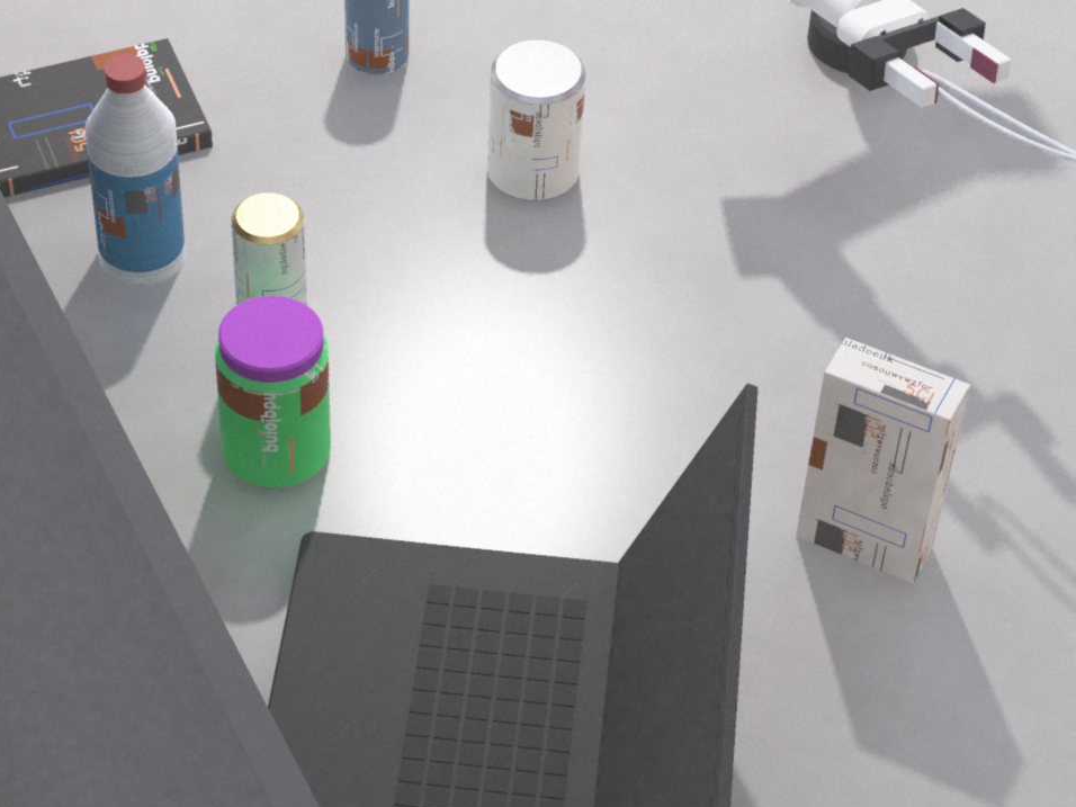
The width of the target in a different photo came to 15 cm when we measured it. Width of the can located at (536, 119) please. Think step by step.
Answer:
Distance ~ 218.2 cm
Edges: (489, 117), (582, 123)
Apparent size = sqrt((582 - 489)**2 + (123 - 117)**2) = 93 px
Focal length ~ 2800 px
True size = distance * apparent size / focal length = 218.2 * 93 / 2800 = 7.2 cm
